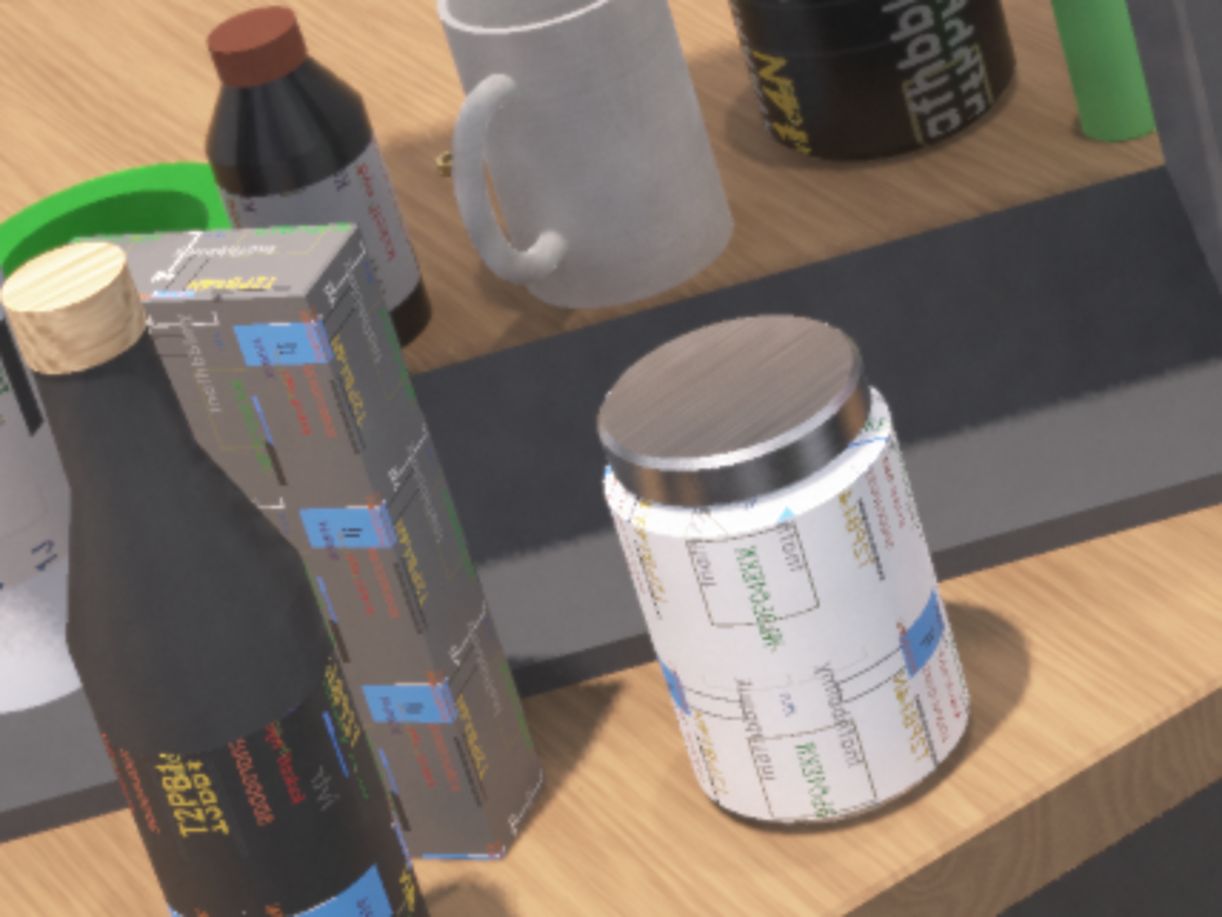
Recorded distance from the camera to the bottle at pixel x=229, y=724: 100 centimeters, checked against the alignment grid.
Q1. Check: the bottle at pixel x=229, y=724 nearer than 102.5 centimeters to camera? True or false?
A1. true

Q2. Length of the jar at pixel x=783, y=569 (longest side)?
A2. 12.7 centimeters

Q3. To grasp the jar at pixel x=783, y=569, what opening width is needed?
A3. 7.2 centimeters

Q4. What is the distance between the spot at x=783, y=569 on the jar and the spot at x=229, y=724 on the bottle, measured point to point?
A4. 14.6 centimeters

